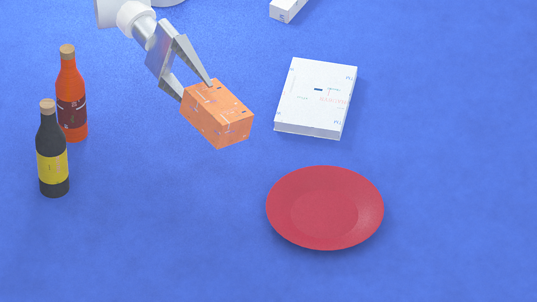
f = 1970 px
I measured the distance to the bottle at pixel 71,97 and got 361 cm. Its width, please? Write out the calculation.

Depth = 361.0 cm, as given
Edges: (56, 94), (85, 92)
Size in the image = √((85 − 56)² + (94 − 92)²) = 29 px
Real size = depth × size in the image ÷ focal length = 361.0 × 29 ÷ 1970 = 5.3 cm
